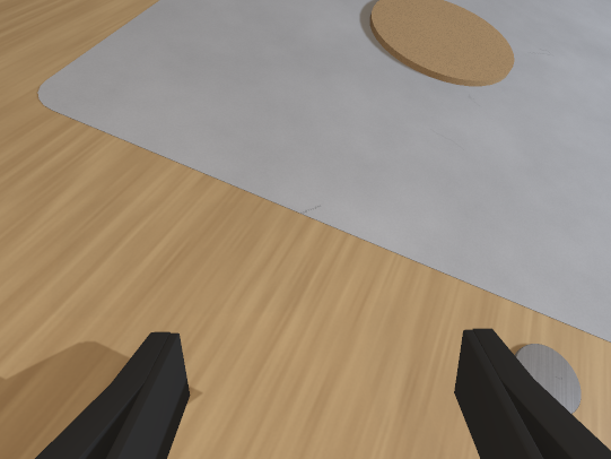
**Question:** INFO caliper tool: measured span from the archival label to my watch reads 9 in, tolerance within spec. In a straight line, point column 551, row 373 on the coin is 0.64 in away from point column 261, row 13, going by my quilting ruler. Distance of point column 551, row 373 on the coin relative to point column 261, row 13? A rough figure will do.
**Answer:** It looks closer to 9 in, so I'd double-check that 0.64 in.

